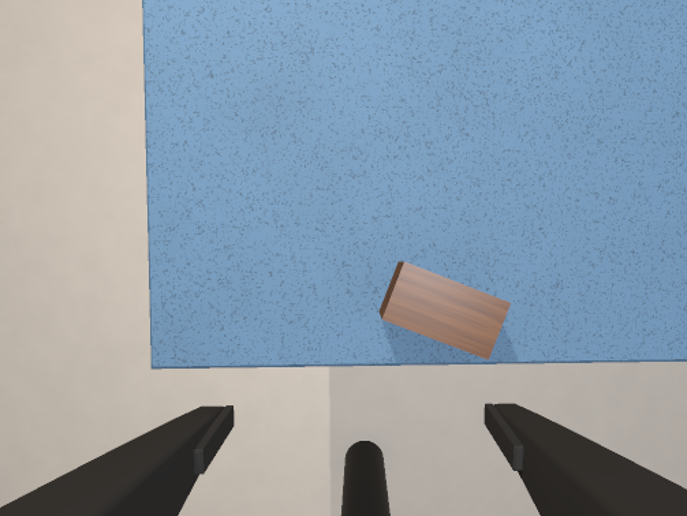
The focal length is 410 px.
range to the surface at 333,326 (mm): 261
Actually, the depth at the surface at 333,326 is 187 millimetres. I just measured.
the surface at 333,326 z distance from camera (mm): 187
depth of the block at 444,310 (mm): 161
